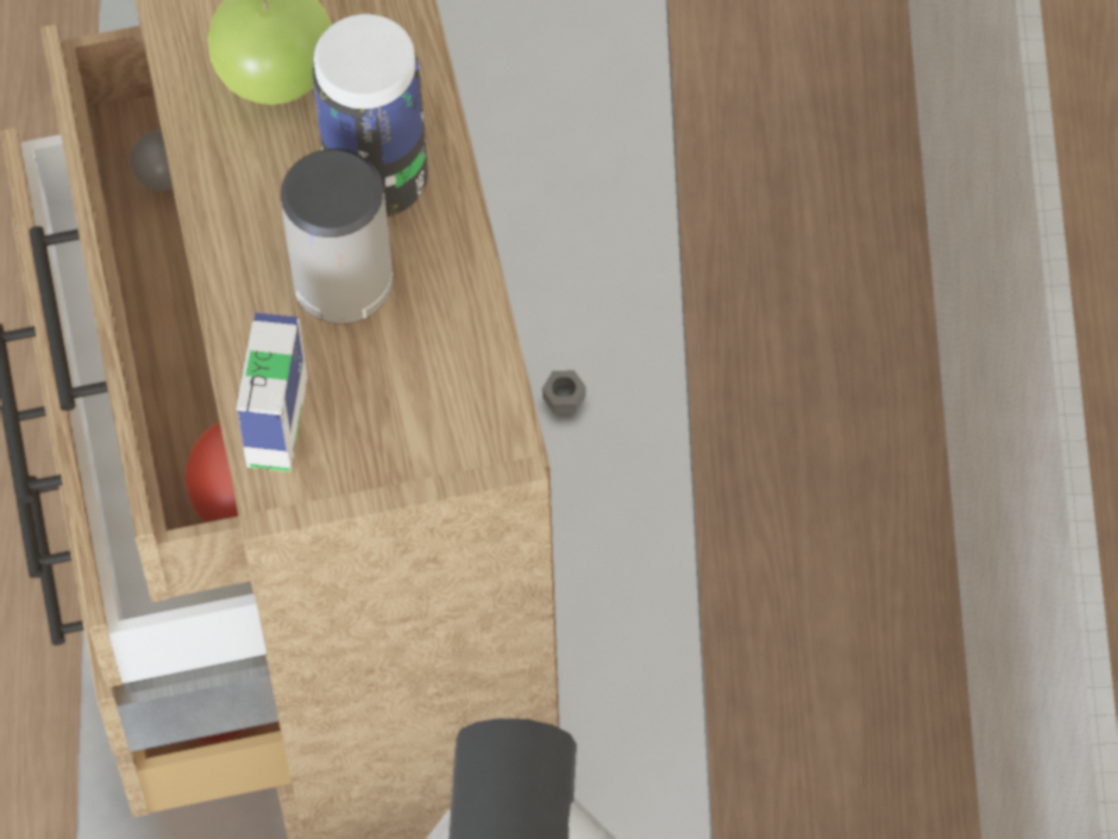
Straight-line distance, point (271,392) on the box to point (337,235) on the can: 0.11 metres.
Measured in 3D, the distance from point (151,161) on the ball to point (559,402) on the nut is 0.6 metres.
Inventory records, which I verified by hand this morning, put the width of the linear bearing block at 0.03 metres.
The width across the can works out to 0.06 metres.
